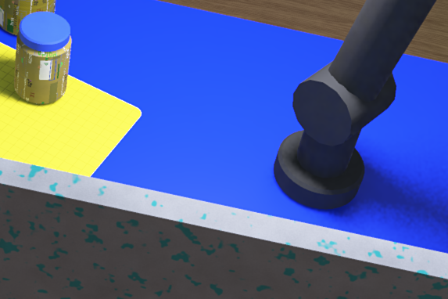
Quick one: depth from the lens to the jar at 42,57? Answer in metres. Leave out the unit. 1.3
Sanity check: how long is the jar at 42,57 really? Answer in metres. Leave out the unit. 0.12
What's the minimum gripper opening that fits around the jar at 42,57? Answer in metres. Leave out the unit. 0.07
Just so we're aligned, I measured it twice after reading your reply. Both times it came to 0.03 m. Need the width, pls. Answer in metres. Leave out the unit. 0.03
